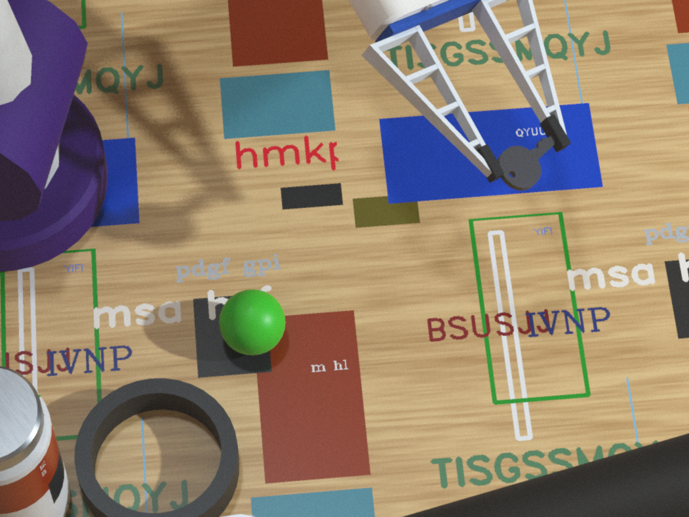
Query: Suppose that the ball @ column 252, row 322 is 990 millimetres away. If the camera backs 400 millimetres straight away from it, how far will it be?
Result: 1390 millimetres
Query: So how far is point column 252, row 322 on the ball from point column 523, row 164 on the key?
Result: 145 millimetres
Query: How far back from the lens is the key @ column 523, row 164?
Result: 939 millimetres
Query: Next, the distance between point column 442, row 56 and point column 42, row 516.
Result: 310 millimetres
